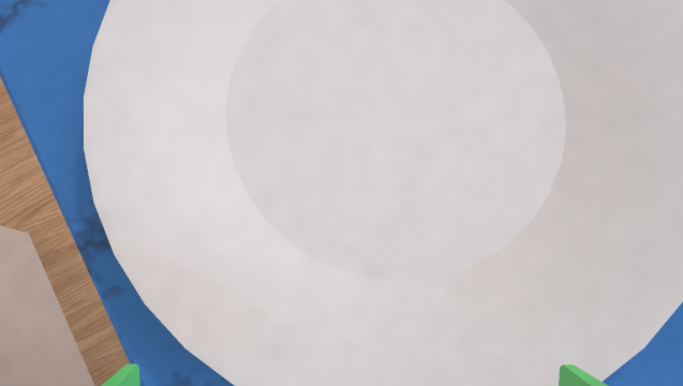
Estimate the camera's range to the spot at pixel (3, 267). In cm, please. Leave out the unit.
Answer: 79.6
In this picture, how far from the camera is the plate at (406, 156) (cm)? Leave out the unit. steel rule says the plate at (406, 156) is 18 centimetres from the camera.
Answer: 18
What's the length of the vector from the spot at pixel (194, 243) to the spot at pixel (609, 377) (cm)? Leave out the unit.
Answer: 12.6
